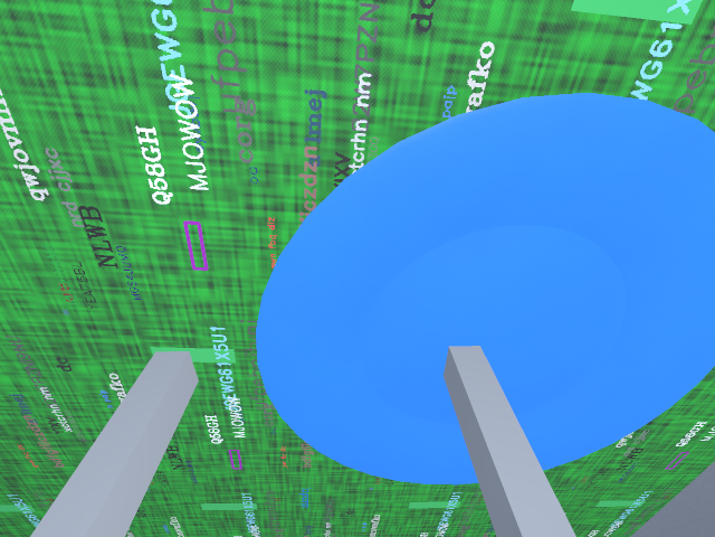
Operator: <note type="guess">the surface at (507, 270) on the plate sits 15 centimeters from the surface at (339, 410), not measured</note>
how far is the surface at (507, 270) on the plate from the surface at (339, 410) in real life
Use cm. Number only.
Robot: 13
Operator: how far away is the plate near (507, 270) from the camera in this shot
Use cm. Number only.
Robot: 17
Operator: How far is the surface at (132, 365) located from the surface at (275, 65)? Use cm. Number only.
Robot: 18
